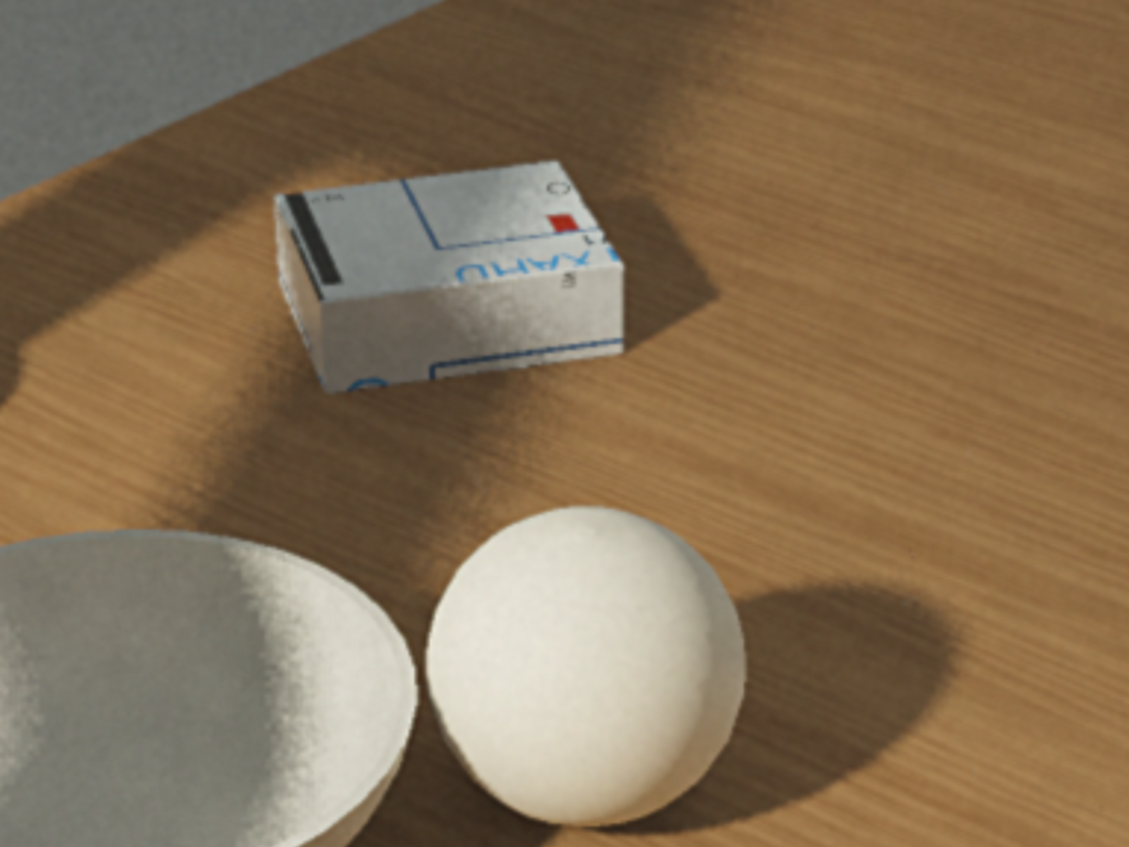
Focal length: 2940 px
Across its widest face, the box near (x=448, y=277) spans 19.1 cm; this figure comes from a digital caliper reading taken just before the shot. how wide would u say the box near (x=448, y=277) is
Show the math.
Real size: about 19.1 cm (given)
So the width is 19.1 cm.
